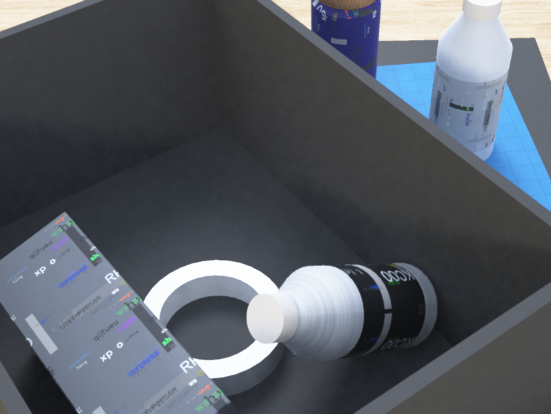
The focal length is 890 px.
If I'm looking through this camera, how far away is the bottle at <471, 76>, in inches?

The camera sees the bottle at <471, 76> at a depth of 28 inches.

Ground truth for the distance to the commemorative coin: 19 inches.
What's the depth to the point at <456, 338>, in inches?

In camera coordinates, the point at <456, 338> has a depth of 25 inches.

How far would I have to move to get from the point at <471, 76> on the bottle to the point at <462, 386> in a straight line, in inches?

From the point at <471, 76> on the bottle to the point at <462, 386> it is 13 inches.

